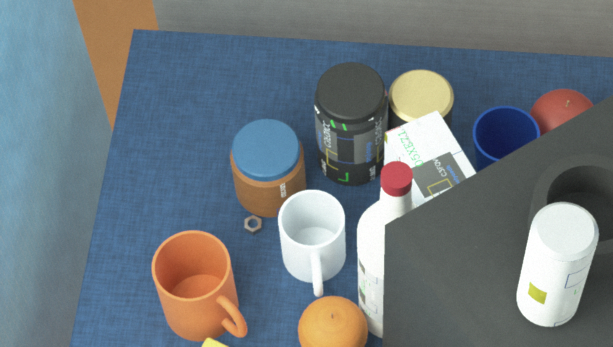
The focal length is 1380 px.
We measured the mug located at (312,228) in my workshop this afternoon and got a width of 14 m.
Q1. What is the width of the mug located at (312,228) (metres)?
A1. That 14 m doesn't fit this picture. I'd estimate 0.071 m.

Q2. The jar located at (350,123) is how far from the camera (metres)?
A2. 1.516 m

